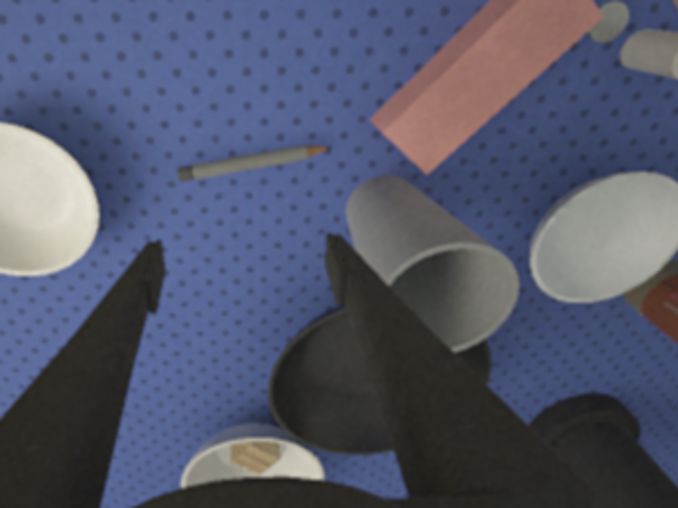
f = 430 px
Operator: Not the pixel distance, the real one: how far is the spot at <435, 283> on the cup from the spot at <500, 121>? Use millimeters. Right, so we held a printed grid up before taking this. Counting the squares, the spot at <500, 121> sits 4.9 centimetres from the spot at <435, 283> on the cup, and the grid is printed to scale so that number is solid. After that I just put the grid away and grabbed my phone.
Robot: 49 mm
